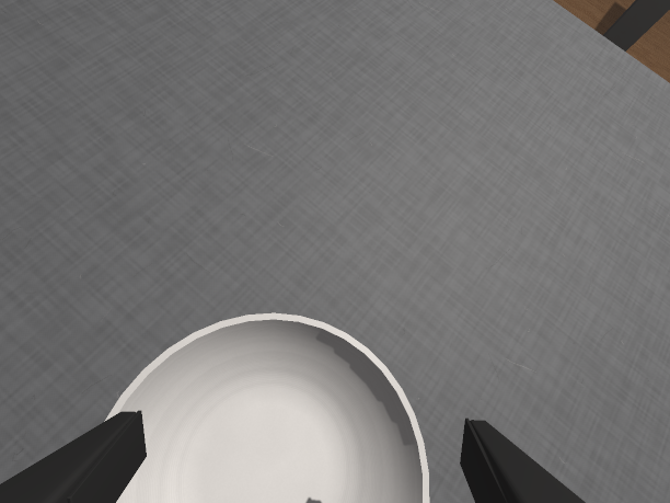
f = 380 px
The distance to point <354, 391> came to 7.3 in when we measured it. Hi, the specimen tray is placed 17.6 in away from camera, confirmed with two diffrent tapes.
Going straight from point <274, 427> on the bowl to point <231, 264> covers 3.5 in.
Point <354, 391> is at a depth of 7.3 in.
